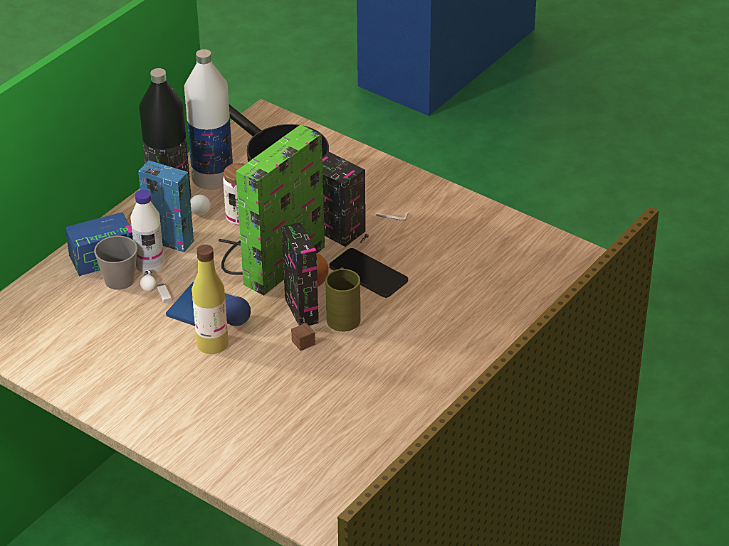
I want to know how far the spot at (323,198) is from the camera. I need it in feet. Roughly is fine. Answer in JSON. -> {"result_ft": 12}
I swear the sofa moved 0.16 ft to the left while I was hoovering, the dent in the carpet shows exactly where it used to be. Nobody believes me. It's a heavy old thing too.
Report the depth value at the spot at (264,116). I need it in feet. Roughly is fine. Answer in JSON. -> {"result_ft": 14}
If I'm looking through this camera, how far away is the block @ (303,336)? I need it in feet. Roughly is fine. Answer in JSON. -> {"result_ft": 12}
